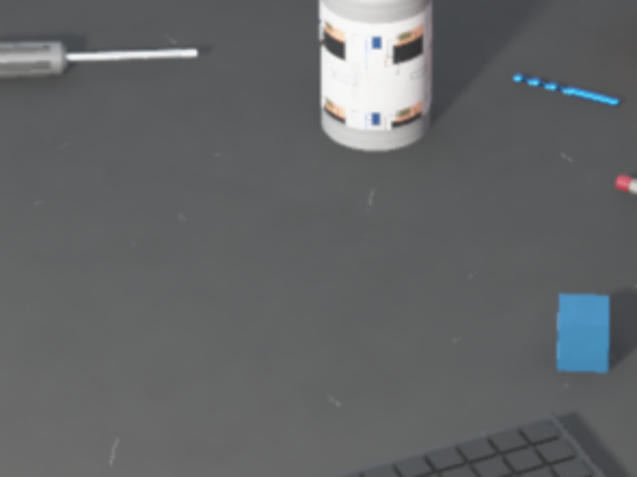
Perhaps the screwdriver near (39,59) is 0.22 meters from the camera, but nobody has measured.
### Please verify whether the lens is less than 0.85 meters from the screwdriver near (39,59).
no

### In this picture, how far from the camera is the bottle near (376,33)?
approximately 2.16 meters

